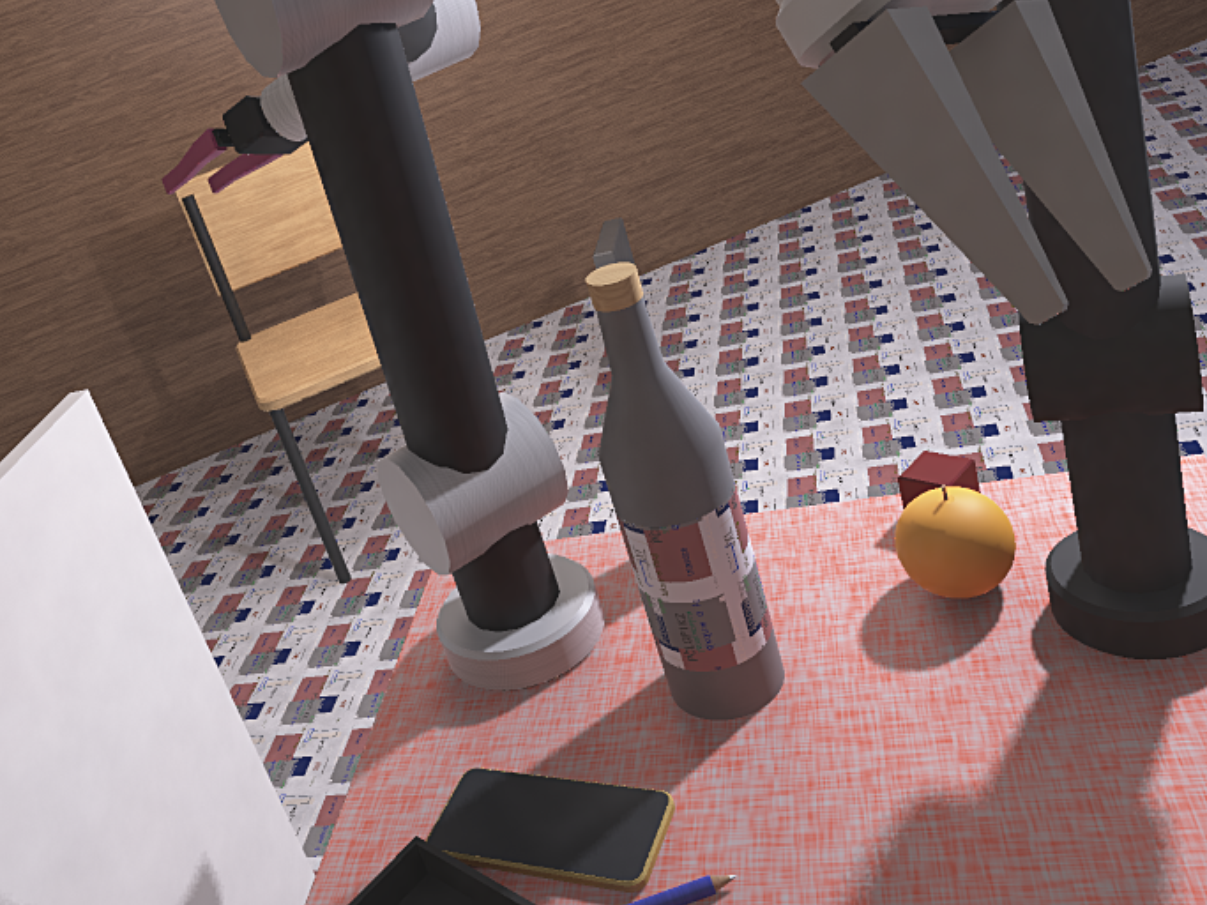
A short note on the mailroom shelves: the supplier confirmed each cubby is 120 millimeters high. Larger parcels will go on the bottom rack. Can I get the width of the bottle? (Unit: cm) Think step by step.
Distance: about 75.5 cm
Edges: (615, 508), (732, 473)
Span in pixels = sqrt((732 - 615)^2 + (508 - 473)^2) = 122 px
Focal length: about 1250 px
Physical span = distance * span in pixels / focal length = 75.5 * 122 / 1250 = 7.4 cm
